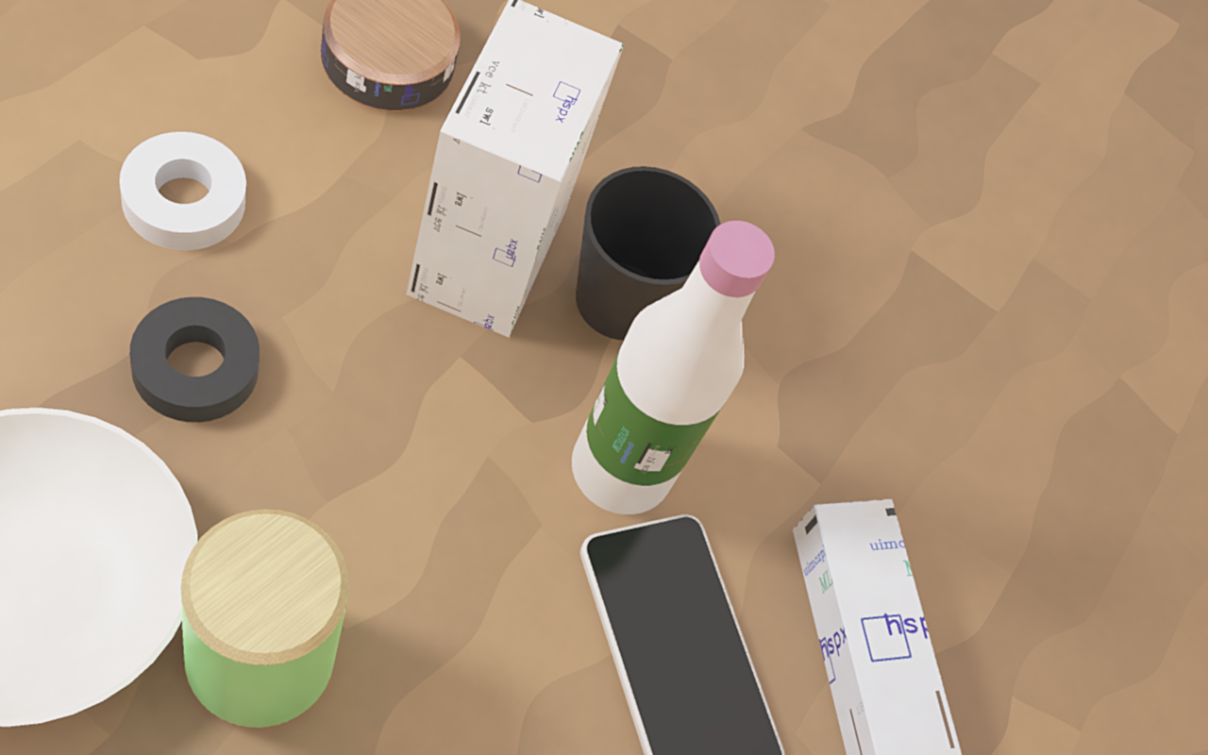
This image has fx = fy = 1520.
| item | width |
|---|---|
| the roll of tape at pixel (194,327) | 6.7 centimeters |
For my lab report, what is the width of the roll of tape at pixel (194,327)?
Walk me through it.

True size ≈ 6.7 cm (your figure)
Answer: 6.7 cm
